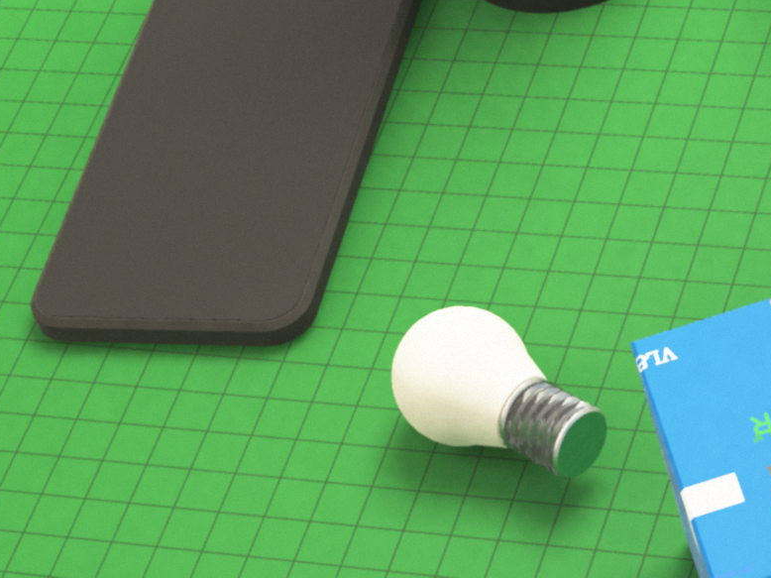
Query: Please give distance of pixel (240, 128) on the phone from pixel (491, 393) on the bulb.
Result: I'd say 130 mm.
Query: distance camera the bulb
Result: Estimated at 735 mm.
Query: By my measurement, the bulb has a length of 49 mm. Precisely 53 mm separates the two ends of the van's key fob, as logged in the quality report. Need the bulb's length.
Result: It's 49 mm long.
